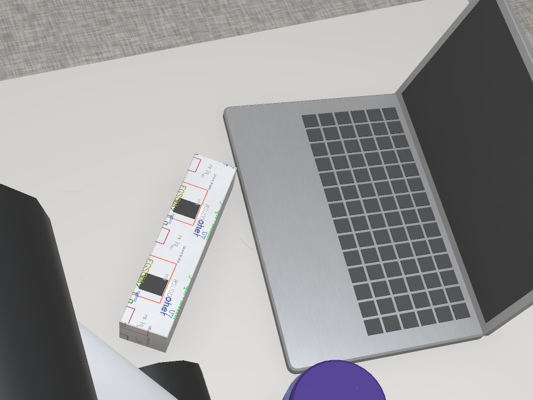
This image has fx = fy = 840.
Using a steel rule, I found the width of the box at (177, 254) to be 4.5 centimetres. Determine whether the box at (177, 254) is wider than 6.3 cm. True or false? false
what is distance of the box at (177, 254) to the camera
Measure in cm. 75.4
